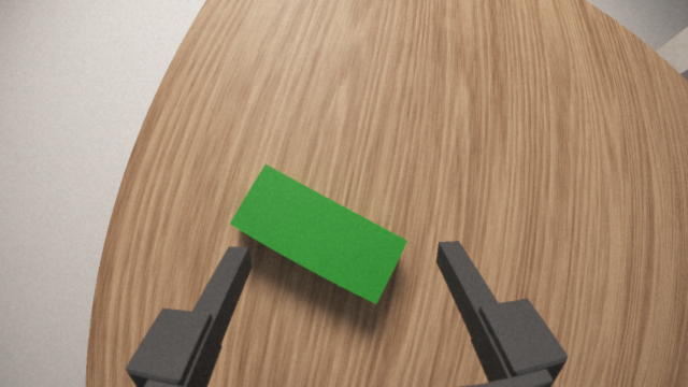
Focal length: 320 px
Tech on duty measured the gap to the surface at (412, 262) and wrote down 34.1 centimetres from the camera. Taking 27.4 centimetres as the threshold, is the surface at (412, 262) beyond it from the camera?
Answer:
yes
